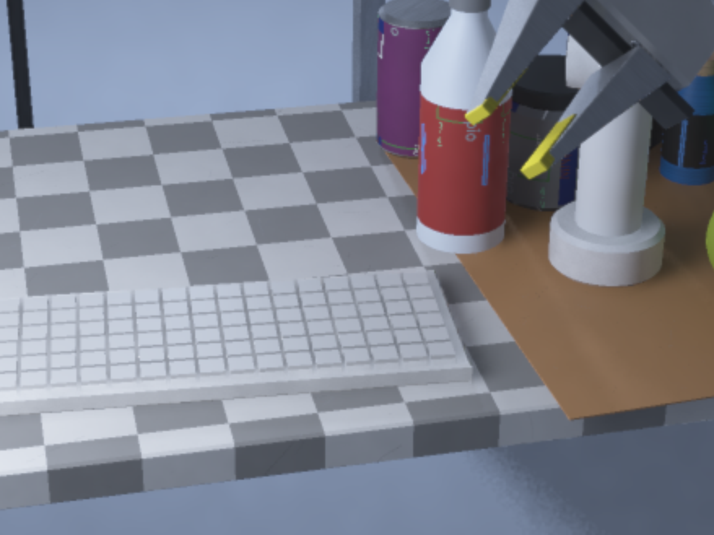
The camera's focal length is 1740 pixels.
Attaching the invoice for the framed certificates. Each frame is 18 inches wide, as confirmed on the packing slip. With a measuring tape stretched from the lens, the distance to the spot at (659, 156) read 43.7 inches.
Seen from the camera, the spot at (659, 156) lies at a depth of 43.7 inches.
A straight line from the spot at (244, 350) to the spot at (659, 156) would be 14.1 inches long.
